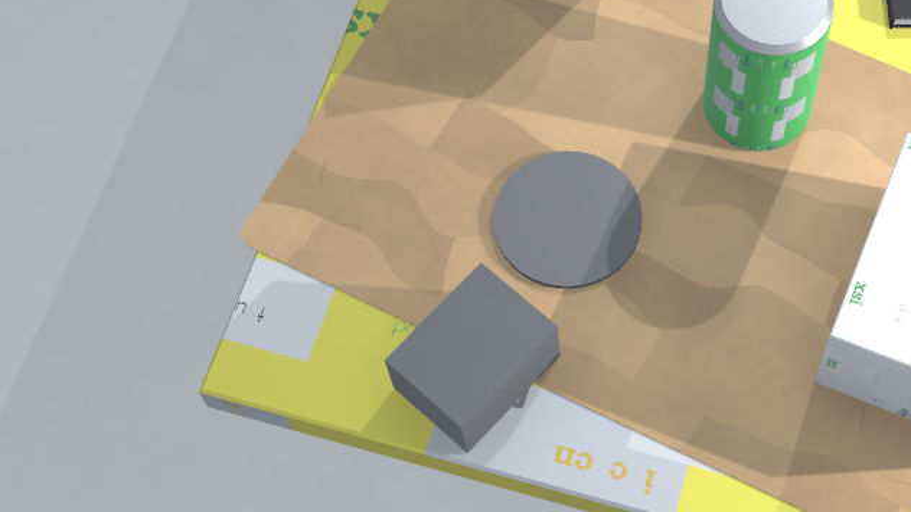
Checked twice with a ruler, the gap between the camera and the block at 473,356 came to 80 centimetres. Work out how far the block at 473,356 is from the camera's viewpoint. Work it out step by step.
Depth ≈ 80.0 cm (from the question)
Answer: 80.0 cm
